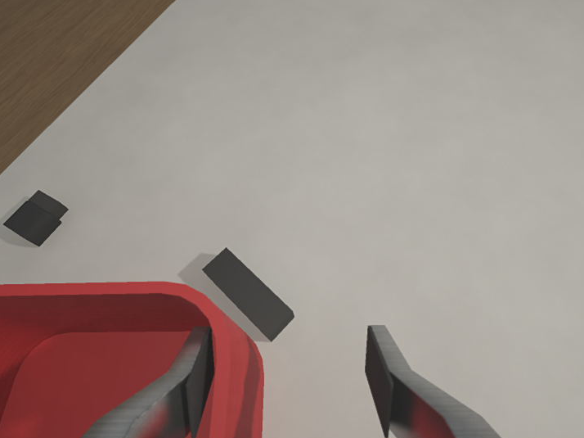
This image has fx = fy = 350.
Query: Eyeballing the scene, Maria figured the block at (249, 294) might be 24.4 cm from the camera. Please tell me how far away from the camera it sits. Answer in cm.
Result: 21 cm
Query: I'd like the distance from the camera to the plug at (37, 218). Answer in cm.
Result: 24.7 cm
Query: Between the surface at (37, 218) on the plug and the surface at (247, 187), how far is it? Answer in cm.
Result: 14.9 cm
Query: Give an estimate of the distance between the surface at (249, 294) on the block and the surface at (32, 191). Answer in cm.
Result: 20.7 cm
